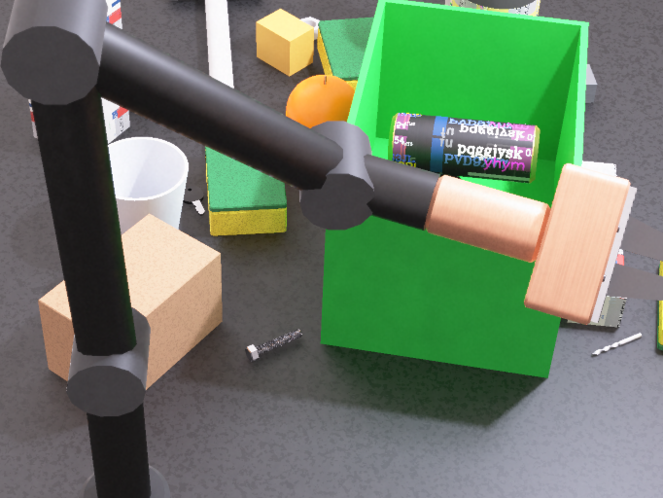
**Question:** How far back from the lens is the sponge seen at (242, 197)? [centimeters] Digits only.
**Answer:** 127.5

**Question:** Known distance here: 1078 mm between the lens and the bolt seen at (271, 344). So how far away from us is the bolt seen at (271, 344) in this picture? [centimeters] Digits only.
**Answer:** 107.8

